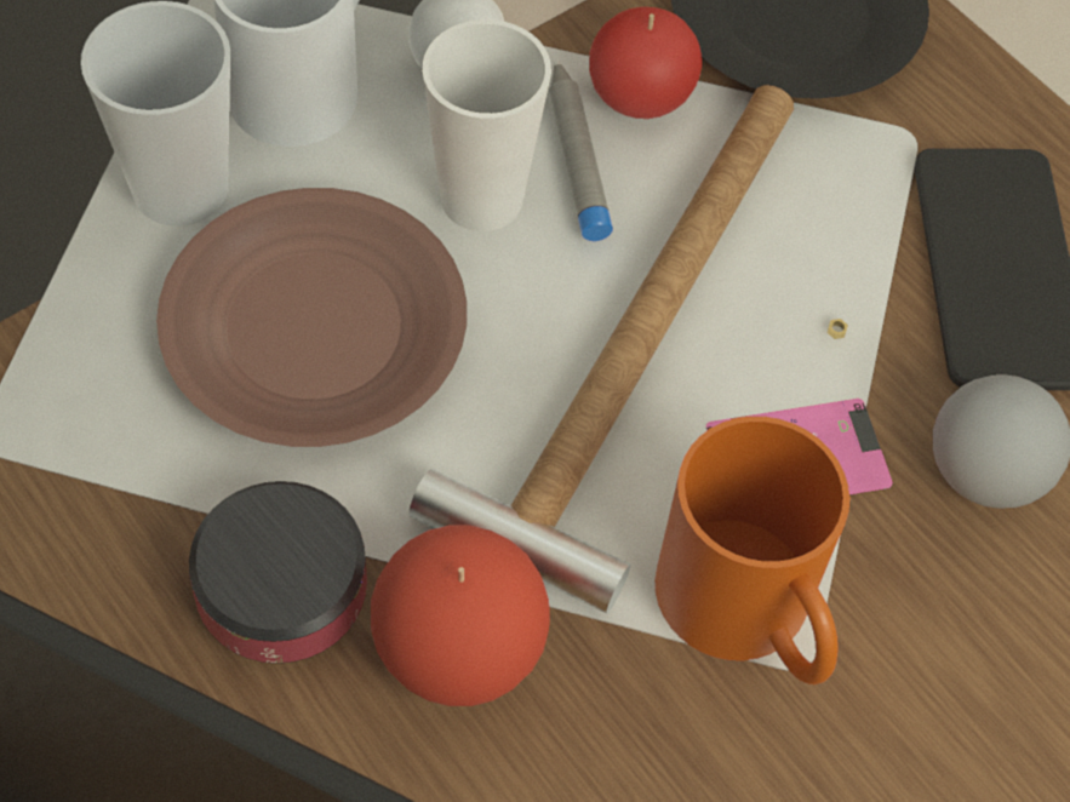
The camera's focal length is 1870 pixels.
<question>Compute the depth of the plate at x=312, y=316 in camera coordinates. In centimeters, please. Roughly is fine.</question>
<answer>Estimated at 101 cm.</answer>
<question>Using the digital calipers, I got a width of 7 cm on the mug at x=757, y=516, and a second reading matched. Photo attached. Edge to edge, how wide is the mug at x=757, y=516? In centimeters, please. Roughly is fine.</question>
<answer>No need to estimate: it's 7 cm.</answer>
